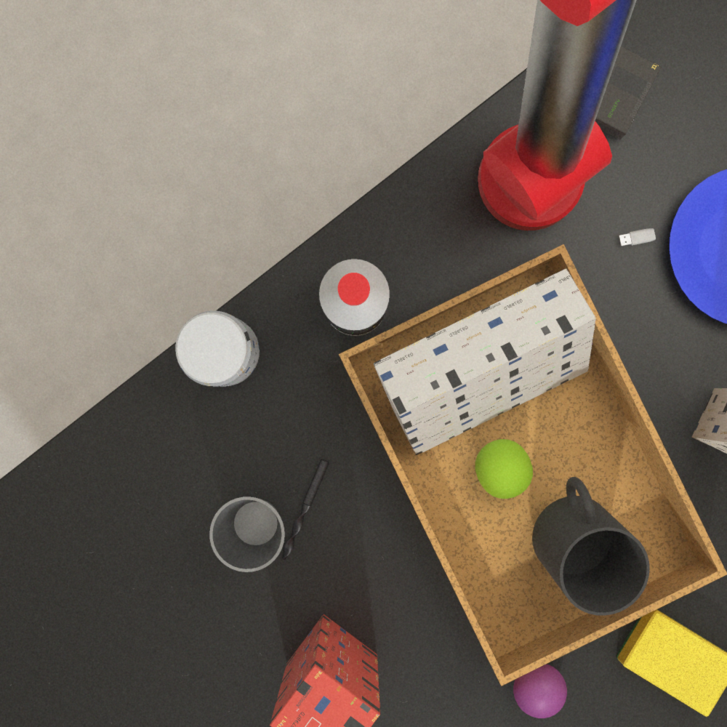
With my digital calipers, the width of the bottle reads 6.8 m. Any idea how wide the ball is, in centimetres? 5.4 cm.
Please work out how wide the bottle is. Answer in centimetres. About 6.8 cm, going by the photo. Is 6.8 m a typo?
